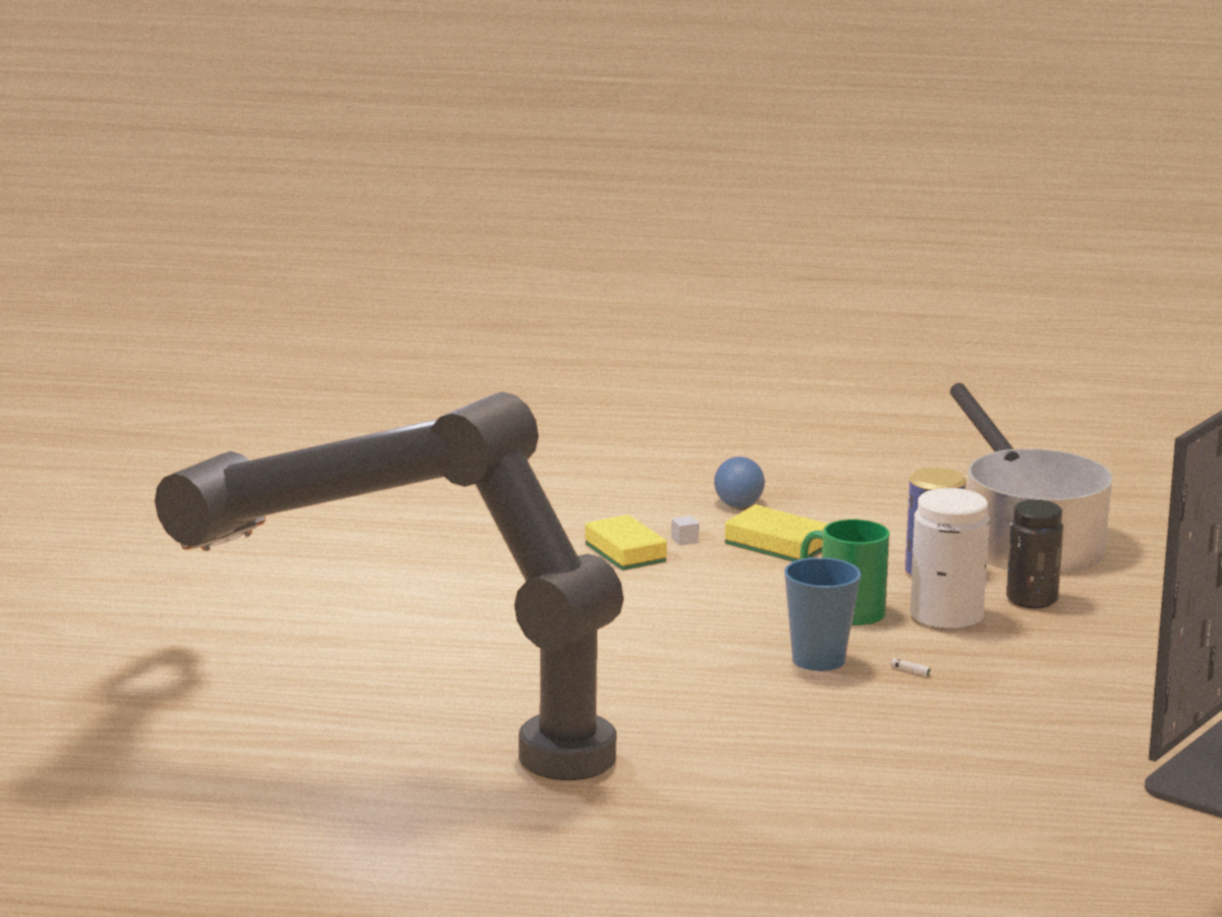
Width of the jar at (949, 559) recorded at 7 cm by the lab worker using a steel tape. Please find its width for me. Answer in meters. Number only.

0.07

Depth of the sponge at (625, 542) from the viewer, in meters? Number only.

3.17

